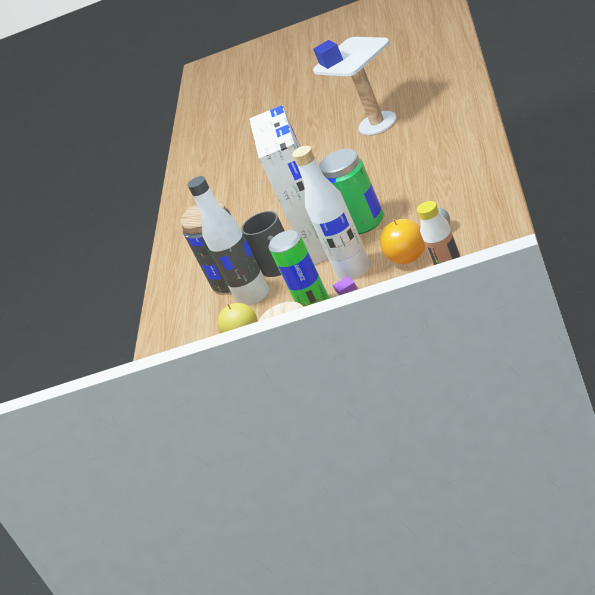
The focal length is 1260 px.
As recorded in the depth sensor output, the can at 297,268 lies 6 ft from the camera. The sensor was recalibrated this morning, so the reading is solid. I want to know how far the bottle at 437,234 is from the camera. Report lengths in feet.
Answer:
6 ft
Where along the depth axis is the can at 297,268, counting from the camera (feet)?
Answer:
6 ft
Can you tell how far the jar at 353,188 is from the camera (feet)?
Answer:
6 ft
